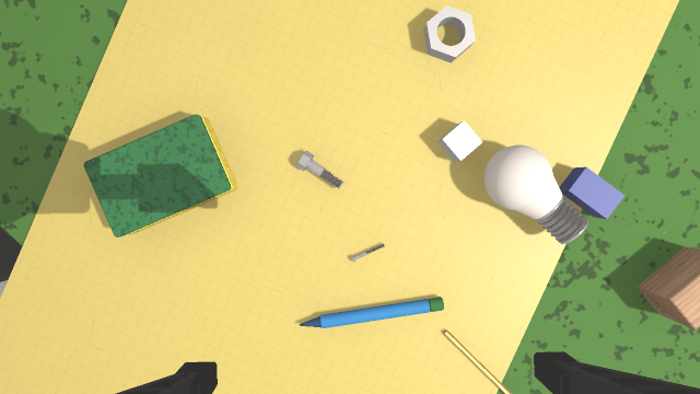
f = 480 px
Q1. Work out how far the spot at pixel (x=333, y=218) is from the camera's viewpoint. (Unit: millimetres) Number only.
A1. 364

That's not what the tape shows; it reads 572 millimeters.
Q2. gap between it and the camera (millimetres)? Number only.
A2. 572

